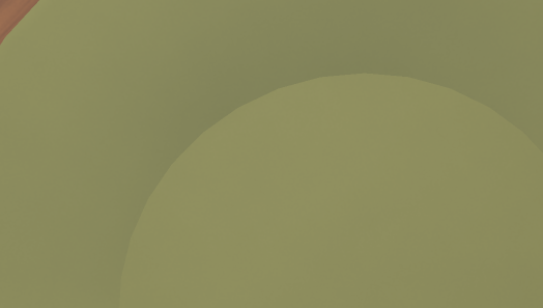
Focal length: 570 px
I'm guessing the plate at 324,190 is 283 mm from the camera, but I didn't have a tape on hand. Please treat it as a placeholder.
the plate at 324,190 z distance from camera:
162 mm
